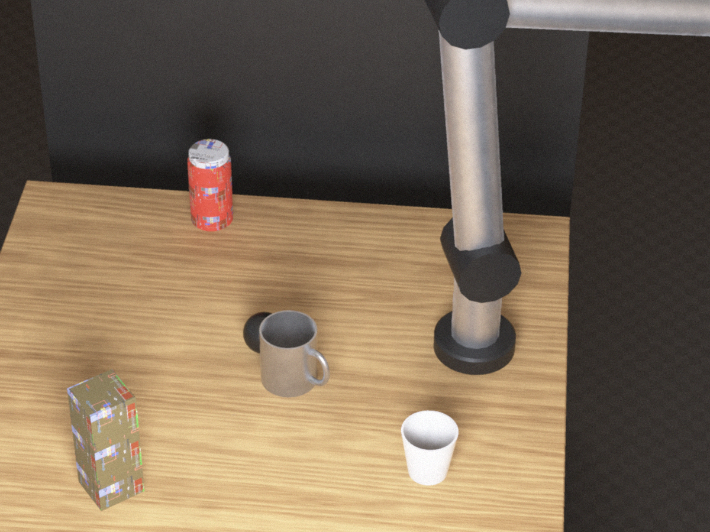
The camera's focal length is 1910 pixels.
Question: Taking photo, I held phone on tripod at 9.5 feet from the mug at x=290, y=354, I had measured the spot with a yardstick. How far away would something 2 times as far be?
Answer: 19 feet

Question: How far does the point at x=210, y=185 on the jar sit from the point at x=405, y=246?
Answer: around 1.1 feet

